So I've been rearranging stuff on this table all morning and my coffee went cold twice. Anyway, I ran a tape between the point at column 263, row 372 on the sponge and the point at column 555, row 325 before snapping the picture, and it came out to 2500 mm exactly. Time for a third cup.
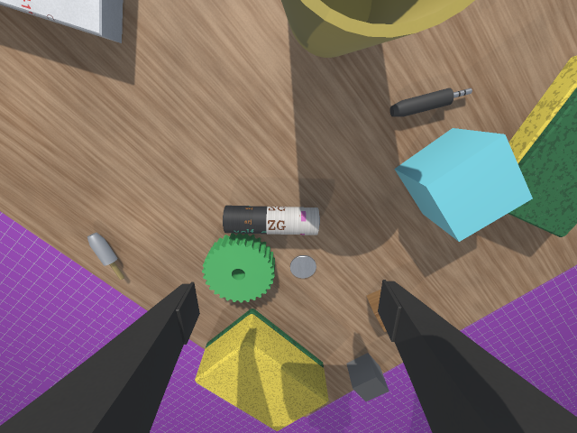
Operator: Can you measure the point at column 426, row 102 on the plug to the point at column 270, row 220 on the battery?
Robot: around 166 mm
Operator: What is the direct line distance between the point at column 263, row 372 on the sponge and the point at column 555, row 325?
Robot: 2500 mm
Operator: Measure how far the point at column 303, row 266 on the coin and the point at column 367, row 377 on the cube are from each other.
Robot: around 170 mm
